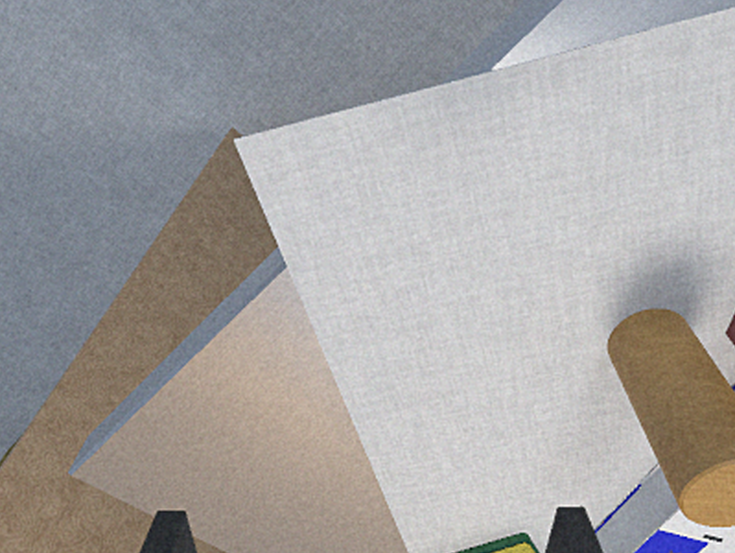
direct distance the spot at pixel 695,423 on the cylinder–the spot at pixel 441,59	100.3 centimetres.
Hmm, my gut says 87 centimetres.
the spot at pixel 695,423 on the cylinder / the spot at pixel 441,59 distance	100.3 centimetres.
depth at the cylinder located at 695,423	19.5 centimetres.
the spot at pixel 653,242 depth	23 centimetres.
